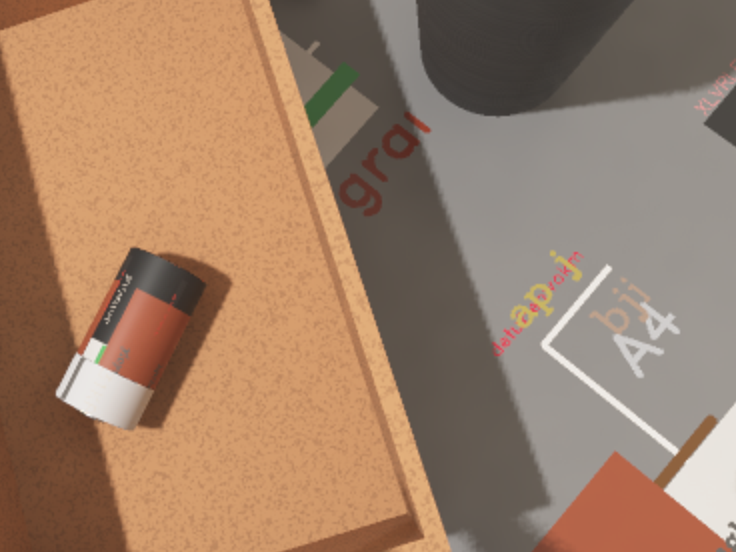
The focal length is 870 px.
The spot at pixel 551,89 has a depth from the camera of 0.274 metres.
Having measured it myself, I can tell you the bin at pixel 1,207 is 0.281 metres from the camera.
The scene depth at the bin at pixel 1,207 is 0.281 metres.
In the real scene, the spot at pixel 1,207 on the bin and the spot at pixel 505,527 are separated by 0.191 metres, point to point.
